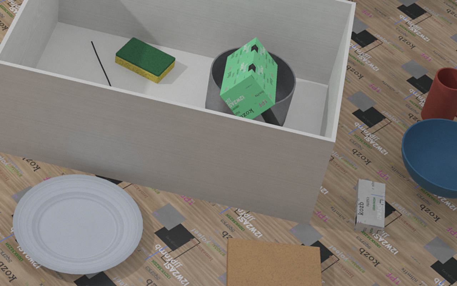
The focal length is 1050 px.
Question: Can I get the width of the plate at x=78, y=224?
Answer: around 0.22 meters

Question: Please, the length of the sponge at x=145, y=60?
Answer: around 0.11 meters

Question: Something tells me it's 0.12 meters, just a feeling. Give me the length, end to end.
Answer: around 0.11 meters

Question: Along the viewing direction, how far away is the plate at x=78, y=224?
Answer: around 1.85 meters

